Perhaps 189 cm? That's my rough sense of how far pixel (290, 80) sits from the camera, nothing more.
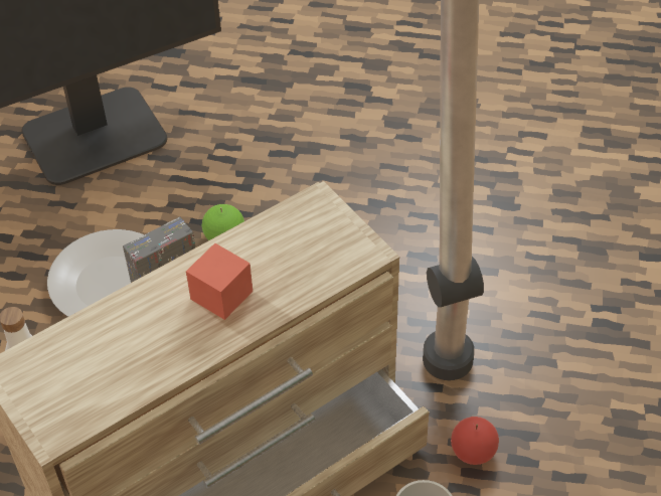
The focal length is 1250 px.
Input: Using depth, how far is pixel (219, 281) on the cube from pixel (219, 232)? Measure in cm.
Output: Somewhere around 49 cm.
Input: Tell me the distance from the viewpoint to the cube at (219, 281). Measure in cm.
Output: That's 149 cm.
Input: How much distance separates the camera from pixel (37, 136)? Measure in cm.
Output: Roughly 218 cm from the viewpoint.
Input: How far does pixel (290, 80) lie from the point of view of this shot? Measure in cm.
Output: It's 227 cm away.
